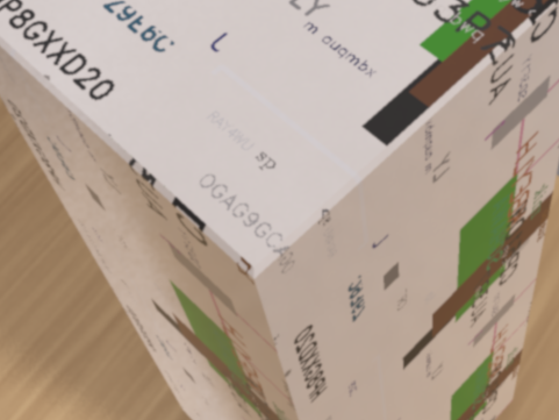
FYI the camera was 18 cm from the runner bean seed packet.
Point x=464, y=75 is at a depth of 14 cm.
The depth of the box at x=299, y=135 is 14 cm.
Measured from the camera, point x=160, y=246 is 16 cm away.
